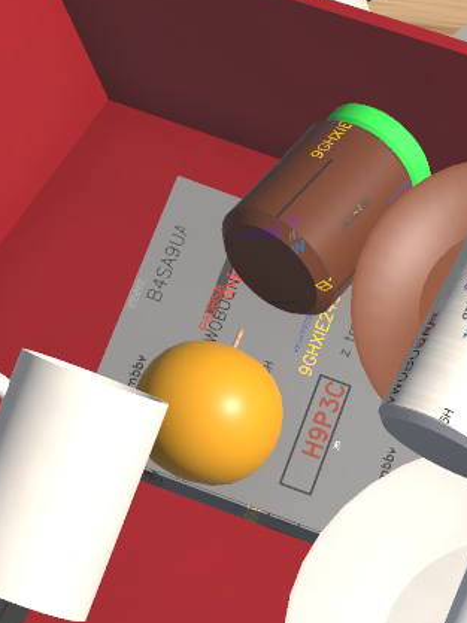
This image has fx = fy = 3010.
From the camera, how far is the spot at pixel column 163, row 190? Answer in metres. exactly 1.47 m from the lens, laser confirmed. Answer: 1.47 m
